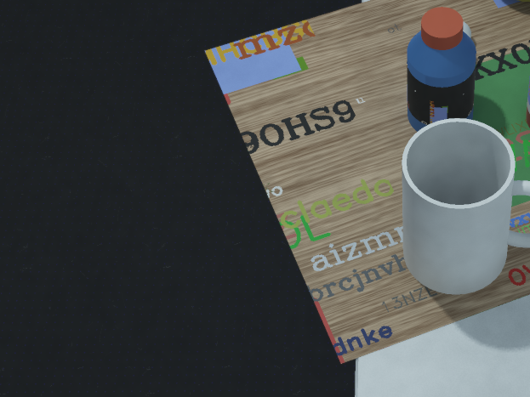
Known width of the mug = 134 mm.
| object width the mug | 134 mm. |
